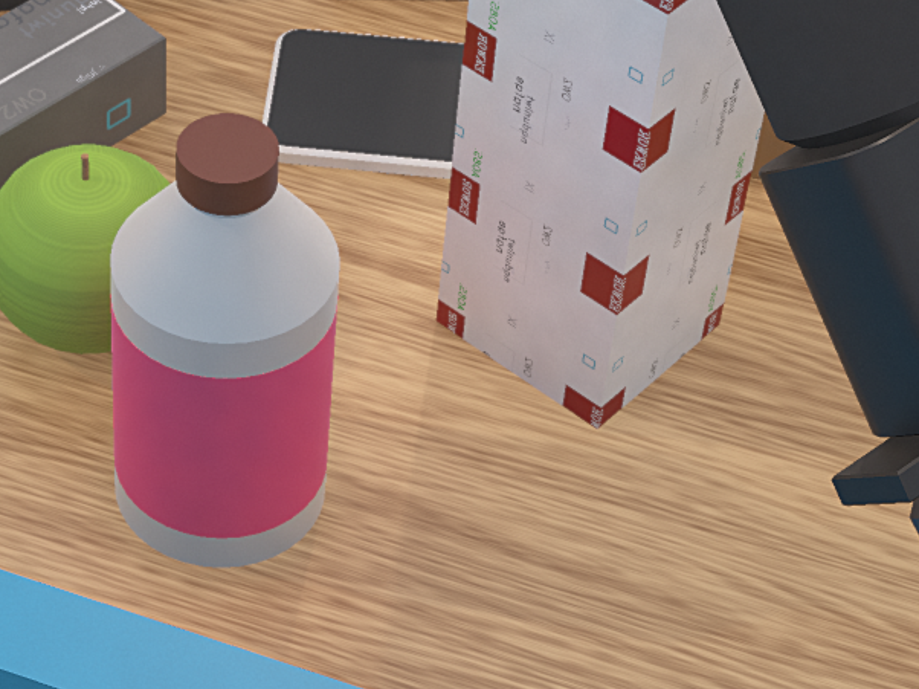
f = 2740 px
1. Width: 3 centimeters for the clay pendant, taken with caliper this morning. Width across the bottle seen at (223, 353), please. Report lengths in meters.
~0.067 meters
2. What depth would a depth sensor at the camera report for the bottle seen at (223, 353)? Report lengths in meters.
~0.808 meters
